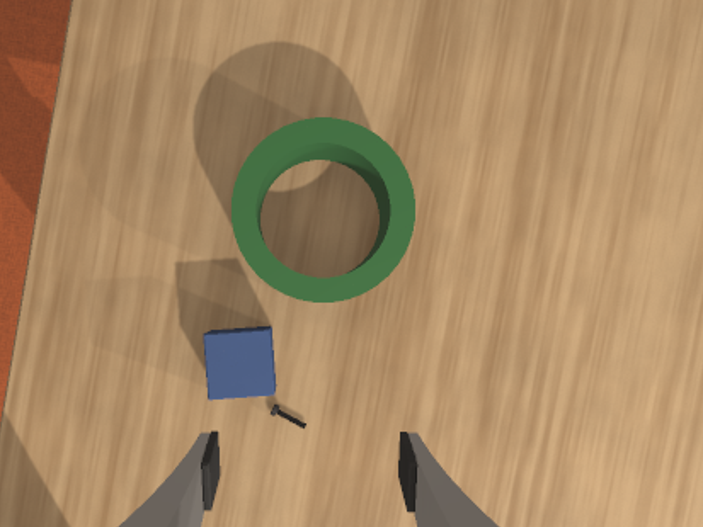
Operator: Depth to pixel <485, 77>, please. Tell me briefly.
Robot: About 436 millimeters from the camera.
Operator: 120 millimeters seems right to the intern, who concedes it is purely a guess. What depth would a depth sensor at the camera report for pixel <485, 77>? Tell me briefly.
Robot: About 436 millimeters.
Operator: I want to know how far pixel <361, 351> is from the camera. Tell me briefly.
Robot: Somewhere near 421 millimeters.
